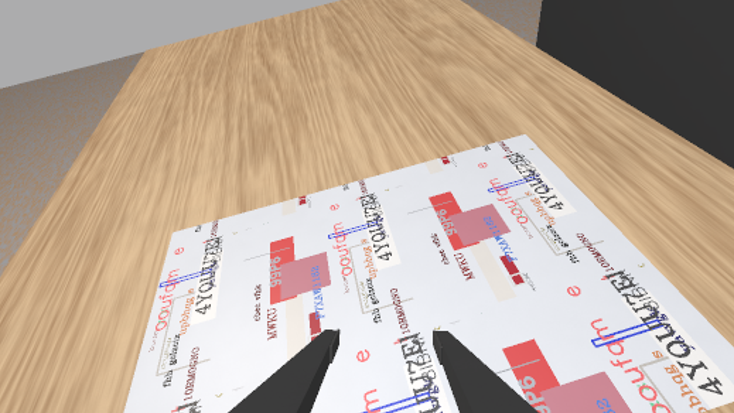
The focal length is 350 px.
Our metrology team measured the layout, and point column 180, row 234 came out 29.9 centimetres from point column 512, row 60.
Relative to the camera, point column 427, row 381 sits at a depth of 13.5 centimetres.
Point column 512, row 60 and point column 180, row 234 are 29.9 centimetres apart.
